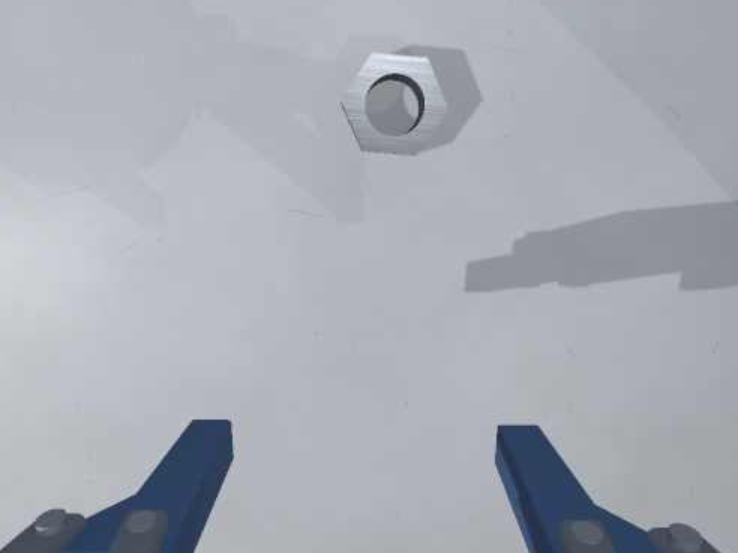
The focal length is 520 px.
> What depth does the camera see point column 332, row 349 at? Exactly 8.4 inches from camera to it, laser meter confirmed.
8.4 inches
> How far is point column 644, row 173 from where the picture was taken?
7.9 inches
